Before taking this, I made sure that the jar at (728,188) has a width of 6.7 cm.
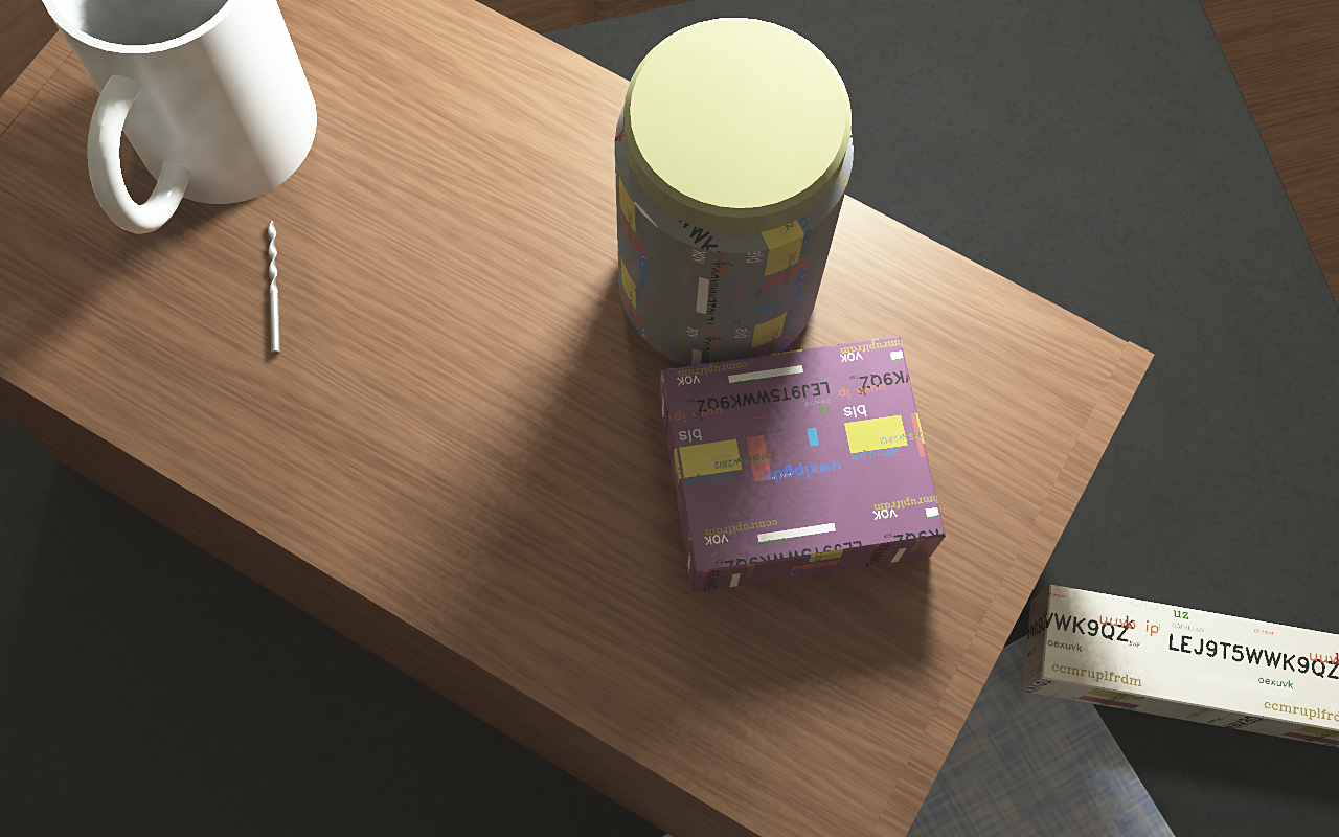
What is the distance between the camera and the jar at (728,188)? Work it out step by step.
Physical span = 6.7 cm (given)
Edge pixels: (617, 194), (846, 187)
Apparent span = √((846 - 617)² + (194 - 187)²) = 229 px
Focal length ≈ 1500 px
Depth = focal length × physical span / apparent span = 1500 × 6.7 / 229 = 43.9 cm
